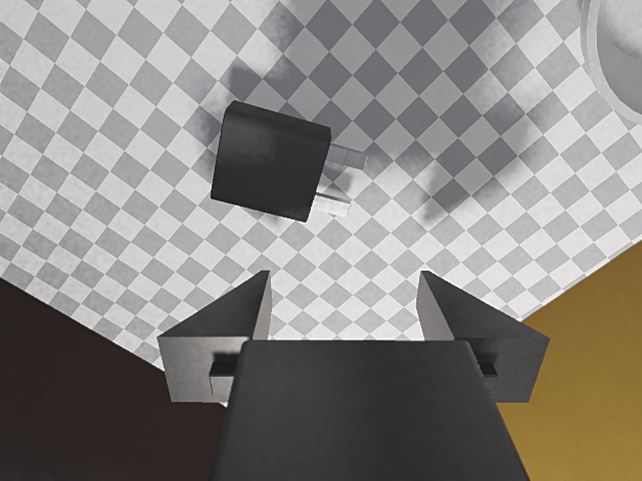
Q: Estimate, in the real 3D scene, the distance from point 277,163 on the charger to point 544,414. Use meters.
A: About 0.523 metres
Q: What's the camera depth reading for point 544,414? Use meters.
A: About 0.518 metres
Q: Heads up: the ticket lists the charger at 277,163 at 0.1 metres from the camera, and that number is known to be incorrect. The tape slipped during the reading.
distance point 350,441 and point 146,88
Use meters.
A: About 0.15 metres
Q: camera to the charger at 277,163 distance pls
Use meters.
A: About 0.16 metres
